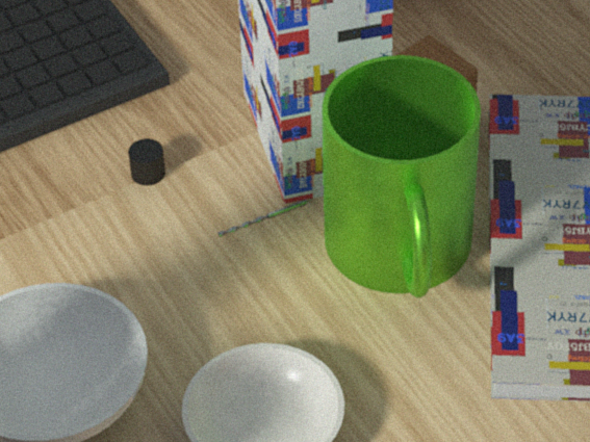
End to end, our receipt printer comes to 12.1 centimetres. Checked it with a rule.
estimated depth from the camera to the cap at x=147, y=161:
105.8 centimetres
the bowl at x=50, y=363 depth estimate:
97.8 centimetres
